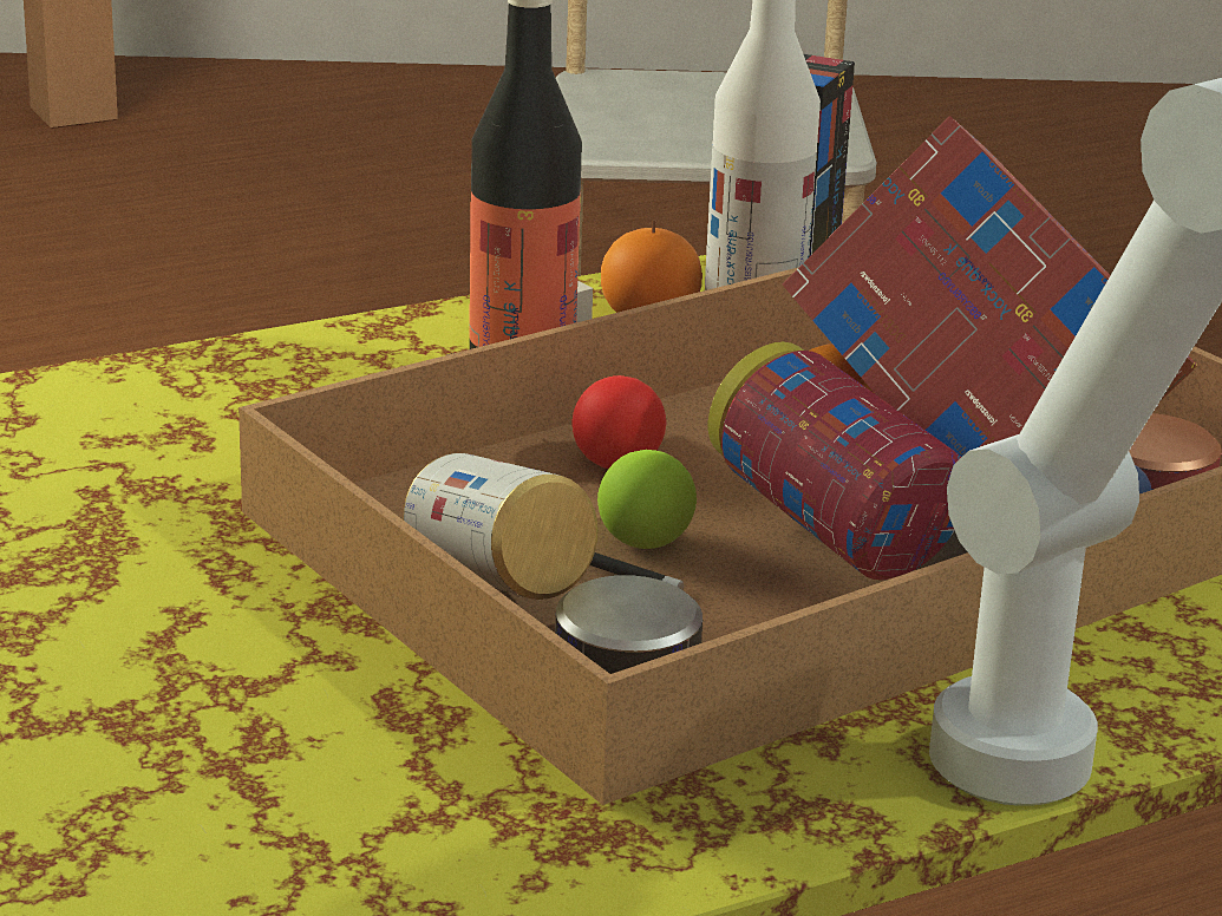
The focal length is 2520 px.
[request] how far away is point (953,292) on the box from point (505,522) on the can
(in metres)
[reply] about 0.32 m
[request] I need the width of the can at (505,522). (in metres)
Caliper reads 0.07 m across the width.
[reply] 0.07 m
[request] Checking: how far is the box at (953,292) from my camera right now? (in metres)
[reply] about 1.56 m
